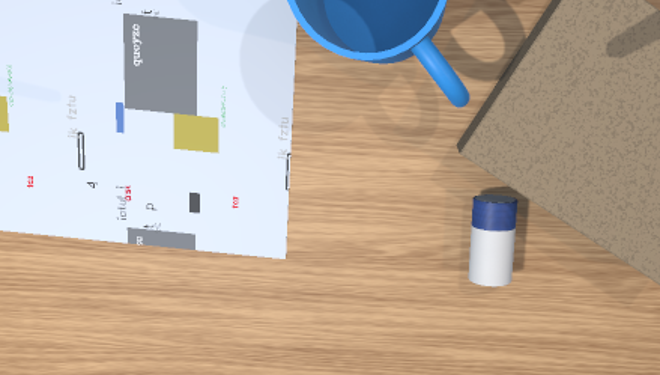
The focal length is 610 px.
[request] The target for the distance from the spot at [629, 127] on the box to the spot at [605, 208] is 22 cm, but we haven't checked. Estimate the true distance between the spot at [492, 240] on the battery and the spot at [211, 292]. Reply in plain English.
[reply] About 18.2 cm apart.
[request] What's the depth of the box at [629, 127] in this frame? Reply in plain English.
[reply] About 29.6 cm.
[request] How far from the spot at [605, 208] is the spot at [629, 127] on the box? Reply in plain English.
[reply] roughly 4.4 cm
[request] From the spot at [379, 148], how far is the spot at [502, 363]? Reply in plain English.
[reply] About 16 cm.
